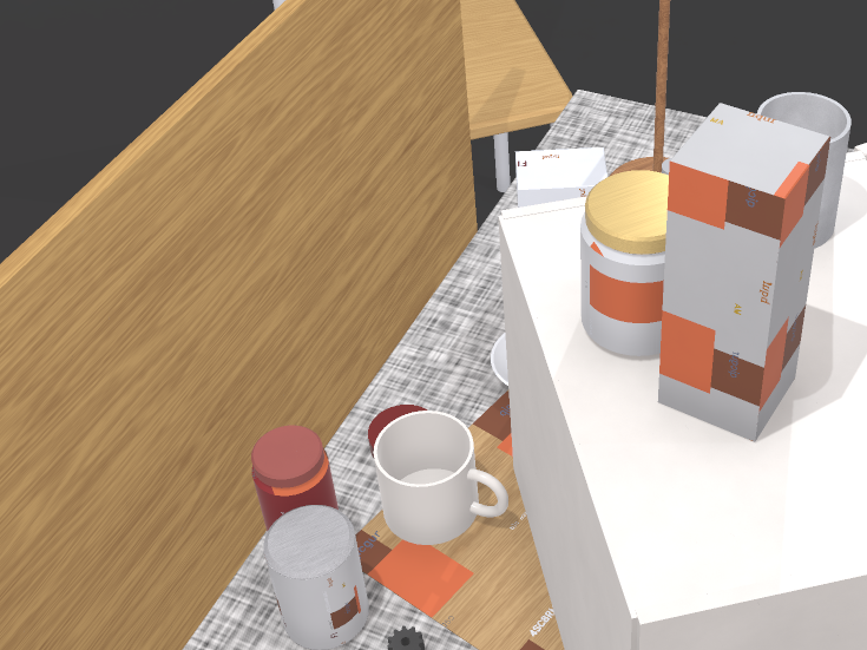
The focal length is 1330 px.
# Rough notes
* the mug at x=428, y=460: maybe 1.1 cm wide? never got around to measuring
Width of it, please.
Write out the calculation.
Depth ~ 120.4 cm
Edges: (382, 500), (473, 453)
Span in pixels = sqrt((473 - 382)**2 + (500 - 453)**2) = 102 px
Actual span = depth * span in pixels / focal length = 120.4 * 102 / 1330 = 9.2 cm
